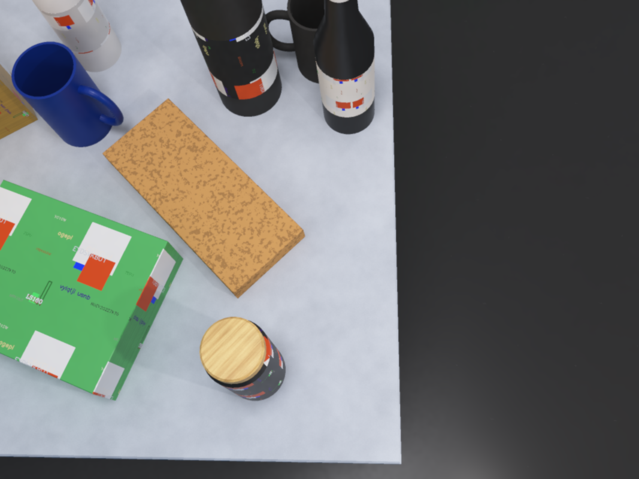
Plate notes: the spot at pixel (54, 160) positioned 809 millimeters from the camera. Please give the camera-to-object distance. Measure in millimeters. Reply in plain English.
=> The distance between the lens and the spot at pixel (54, 160) is 809 millimeters.
